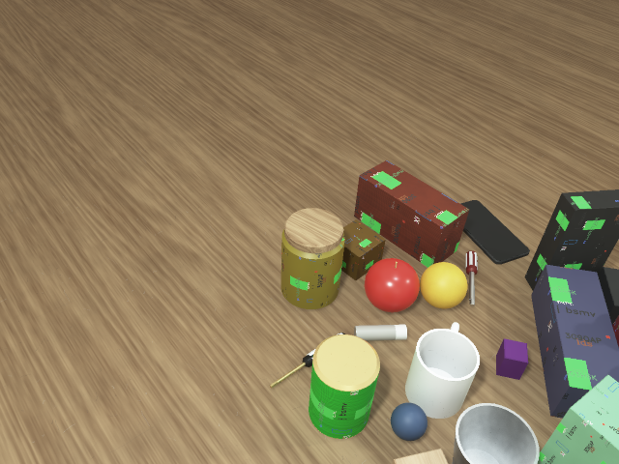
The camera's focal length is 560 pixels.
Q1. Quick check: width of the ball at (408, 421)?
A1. Approximately 4.1 cm.

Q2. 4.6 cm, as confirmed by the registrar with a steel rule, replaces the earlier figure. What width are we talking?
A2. 4.6 cm wide.

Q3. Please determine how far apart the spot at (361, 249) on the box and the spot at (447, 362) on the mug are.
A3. I get 23.2 cm.

